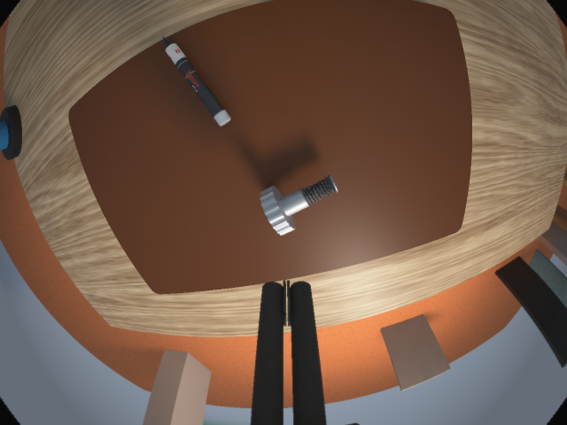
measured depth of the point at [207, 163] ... 6 inches
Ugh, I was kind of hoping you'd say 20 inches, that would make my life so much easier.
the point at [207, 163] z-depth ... 6 inches
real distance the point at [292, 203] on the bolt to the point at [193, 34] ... 6 inches
